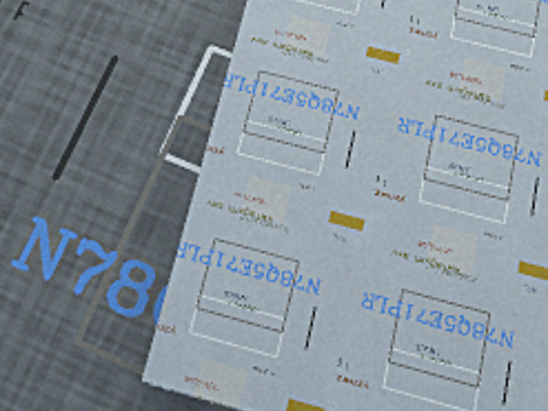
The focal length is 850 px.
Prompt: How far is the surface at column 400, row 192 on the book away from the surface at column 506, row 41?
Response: approx 8.4 cm

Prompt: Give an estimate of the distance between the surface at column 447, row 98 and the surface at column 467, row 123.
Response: Just about 1.3 cm.

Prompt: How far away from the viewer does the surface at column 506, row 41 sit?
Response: Roughly 38 cm.

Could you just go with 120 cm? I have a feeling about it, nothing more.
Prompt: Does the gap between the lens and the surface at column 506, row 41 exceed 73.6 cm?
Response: Nope

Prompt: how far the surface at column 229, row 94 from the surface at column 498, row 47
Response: 11.7 cm

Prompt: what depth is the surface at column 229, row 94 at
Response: 35.8 cm, roughly.

